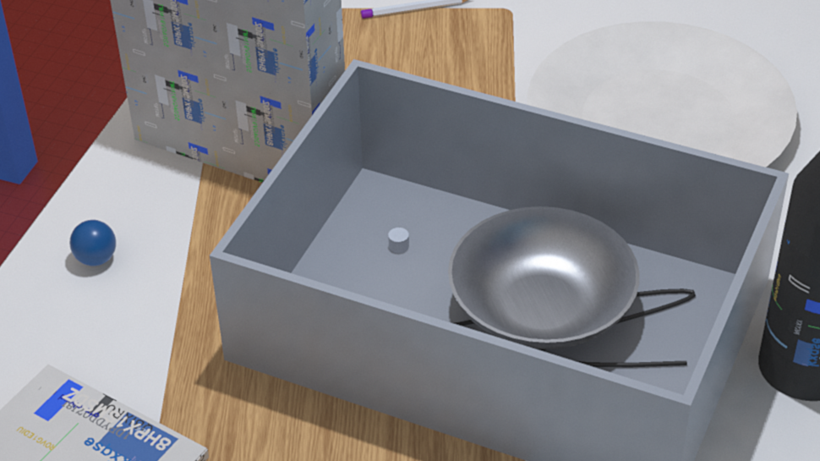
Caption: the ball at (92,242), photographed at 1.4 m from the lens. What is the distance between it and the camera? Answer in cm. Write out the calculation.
Distance = 140.0 cm (your figure)
Answer: 140.0 cm
